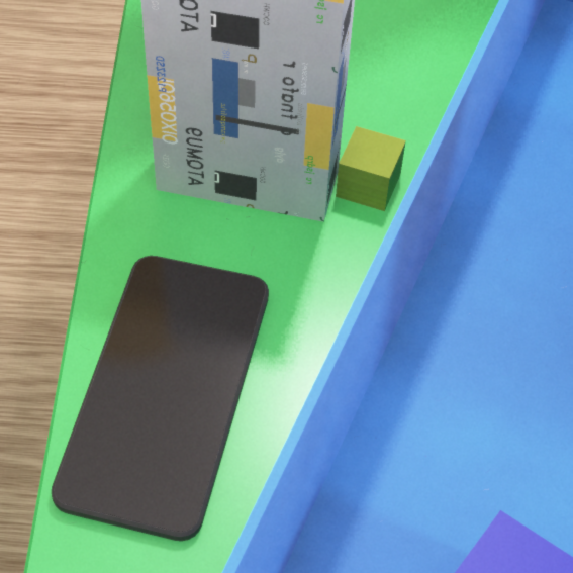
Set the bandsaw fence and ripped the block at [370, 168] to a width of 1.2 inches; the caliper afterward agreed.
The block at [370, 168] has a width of 1.2 inches.
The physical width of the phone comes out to 2.7 inches.
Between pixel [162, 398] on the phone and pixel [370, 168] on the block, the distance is 6.3 inches.
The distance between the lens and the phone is 24 inches.
